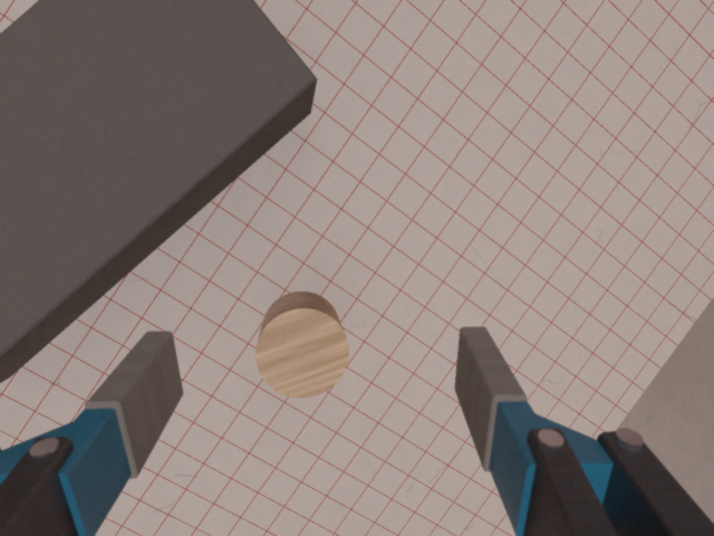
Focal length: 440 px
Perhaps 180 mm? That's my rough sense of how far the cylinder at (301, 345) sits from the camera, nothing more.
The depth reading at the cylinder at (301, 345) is 162 mm.
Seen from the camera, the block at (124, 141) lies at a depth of 126 mm.
